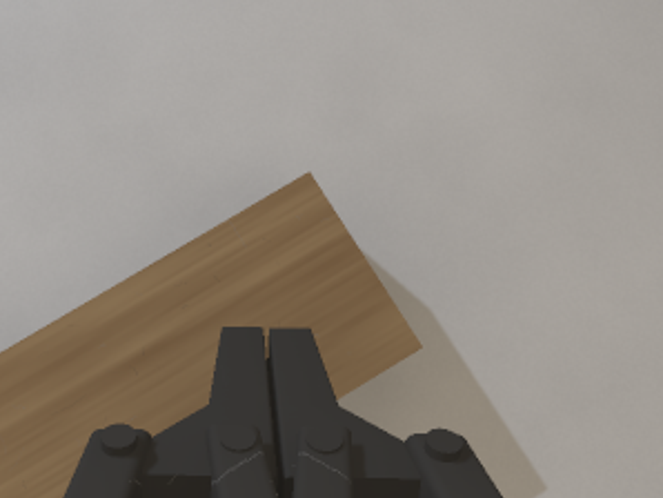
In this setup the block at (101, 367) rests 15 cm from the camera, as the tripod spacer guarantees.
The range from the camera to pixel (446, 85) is 19 cm.
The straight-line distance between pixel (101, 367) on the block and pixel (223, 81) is 7 cm.
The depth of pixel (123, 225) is 18 cm.
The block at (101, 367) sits 15 cm from the camera.
